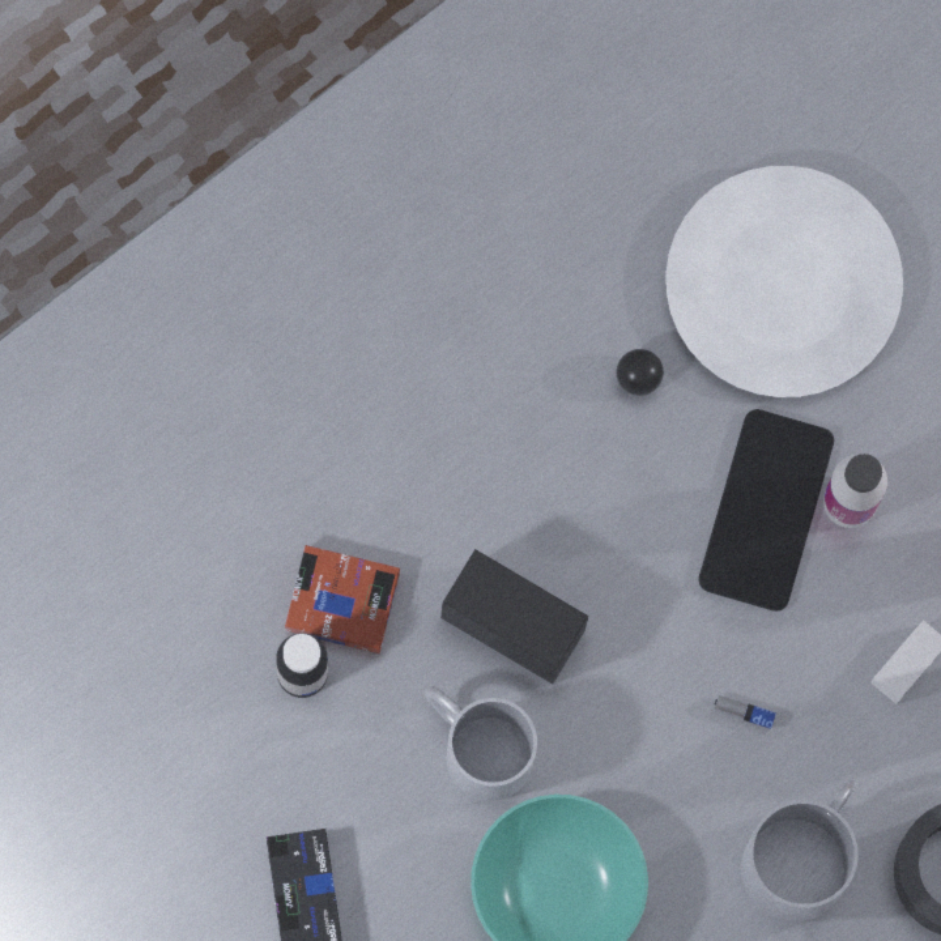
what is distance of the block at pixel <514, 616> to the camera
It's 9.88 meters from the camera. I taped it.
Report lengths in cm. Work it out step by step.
Distance from the camera = 988.0 cm (from the question)
So the depth is 988.0 cm.
